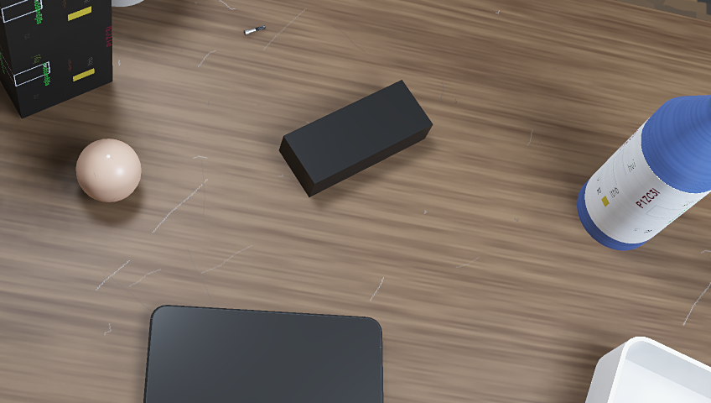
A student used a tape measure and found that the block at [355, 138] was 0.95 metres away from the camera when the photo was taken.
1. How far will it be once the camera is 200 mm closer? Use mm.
750 mm
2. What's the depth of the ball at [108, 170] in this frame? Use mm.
860 mm
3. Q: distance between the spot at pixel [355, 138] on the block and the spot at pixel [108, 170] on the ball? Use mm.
232 mm
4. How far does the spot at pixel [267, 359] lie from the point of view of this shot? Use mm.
866 mm
